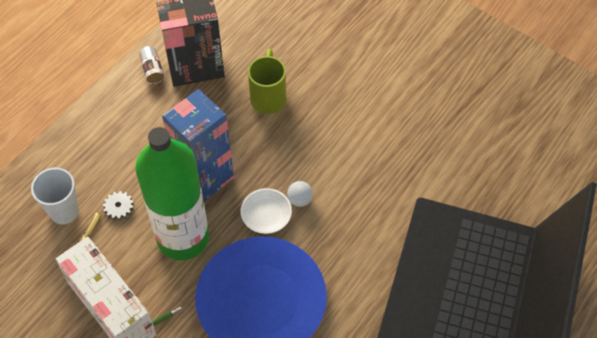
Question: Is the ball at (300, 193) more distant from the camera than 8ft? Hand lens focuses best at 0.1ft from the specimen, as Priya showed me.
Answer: No

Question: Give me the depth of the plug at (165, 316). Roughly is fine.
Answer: About 5ft

